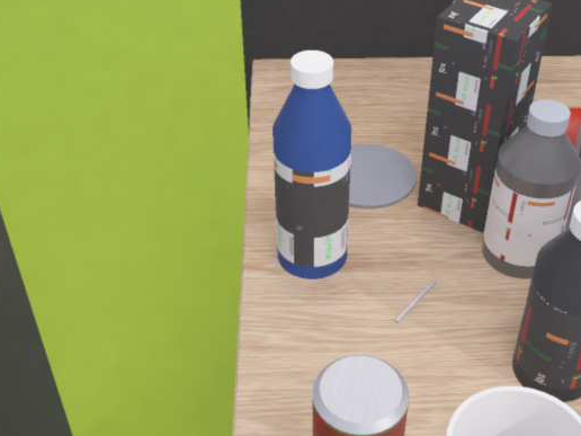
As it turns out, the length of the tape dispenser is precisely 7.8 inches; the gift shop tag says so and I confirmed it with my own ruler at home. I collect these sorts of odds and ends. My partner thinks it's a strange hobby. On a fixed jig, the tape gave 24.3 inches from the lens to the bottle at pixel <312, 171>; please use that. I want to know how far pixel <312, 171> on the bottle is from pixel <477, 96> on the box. Around 5.7 inches
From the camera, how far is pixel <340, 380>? Around 18 inches
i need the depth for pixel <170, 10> Around 100.9 inches
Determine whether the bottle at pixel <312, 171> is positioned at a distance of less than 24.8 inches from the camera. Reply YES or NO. YES
